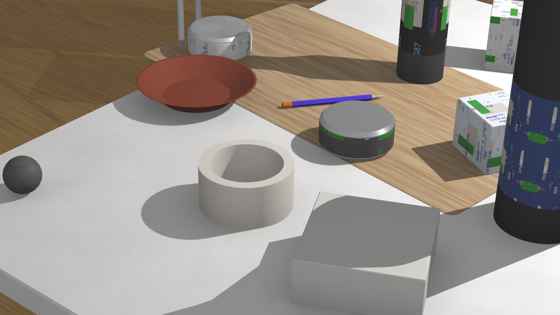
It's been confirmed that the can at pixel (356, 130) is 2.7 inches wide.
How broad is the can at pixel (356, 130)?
2.7 inches
